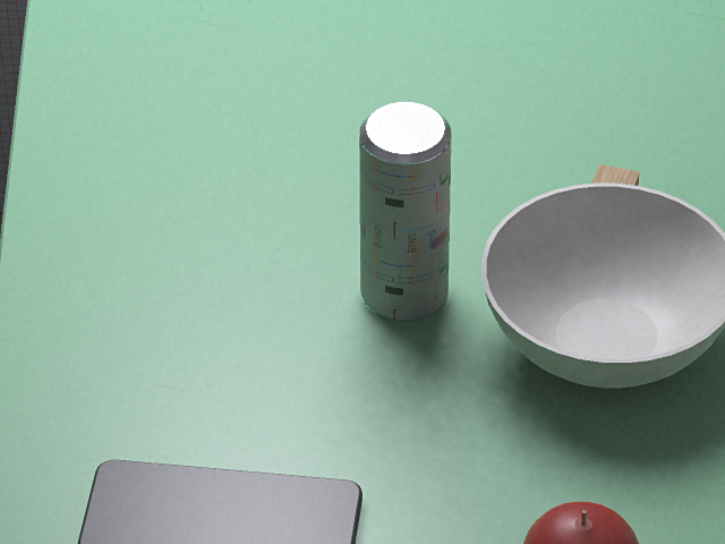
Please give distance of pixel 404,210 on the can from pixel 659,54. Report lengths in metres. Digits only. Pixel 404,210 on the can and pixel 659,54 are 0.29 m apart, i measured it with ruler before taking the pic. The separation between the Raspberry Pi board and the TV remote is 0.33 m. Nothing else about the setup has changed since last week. 0.29
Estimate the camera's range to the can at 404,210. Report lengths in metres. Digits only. 1.62
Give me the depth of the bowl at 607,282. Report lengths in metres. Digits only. 1.7
